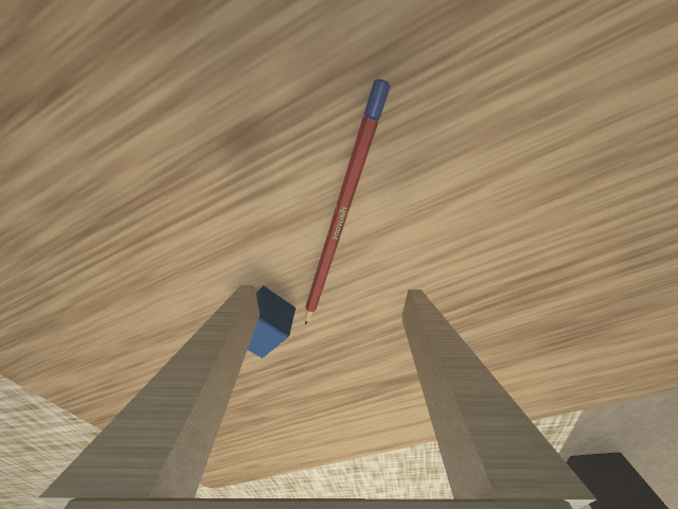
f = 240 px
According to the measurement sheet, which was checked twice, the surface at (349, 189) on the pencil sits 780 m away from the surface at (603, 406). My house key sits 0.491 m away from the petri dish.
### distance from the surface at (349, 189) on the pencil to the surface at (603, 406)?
I think there's been a mix-up: it looks like 2.624 m, not 780 m.

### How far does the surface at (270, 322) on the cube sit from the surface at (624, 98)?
about 0.202 m

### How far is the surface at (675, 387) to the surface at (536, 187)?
about 0.26 m

